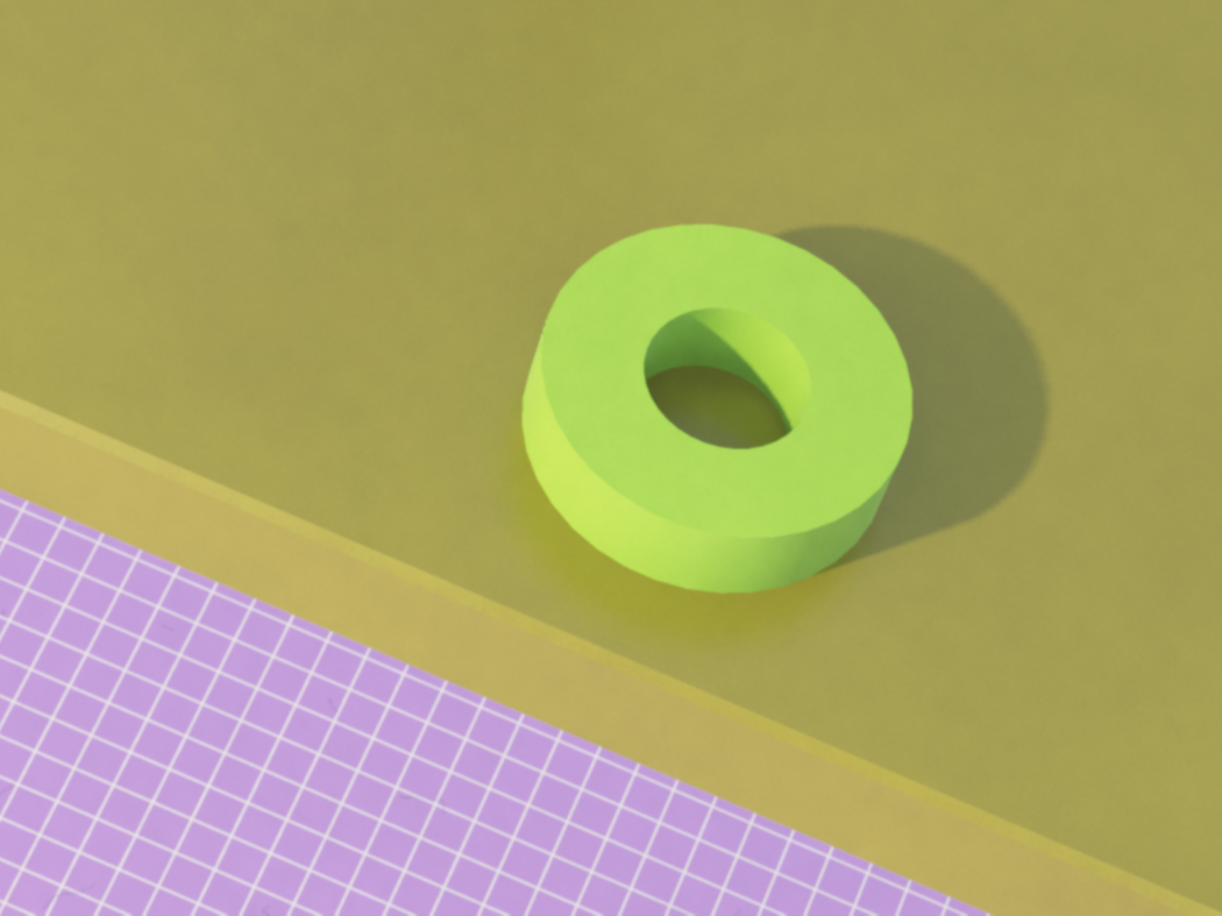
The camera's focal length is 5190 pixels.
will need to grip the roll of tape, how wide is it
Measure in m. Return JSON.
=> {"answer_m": 0.07}
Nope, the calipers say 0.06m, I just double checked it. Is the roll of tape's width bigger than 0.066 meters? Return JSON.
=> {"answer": false}
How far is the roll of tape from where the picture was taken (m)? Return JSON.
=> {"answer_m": 0.82}
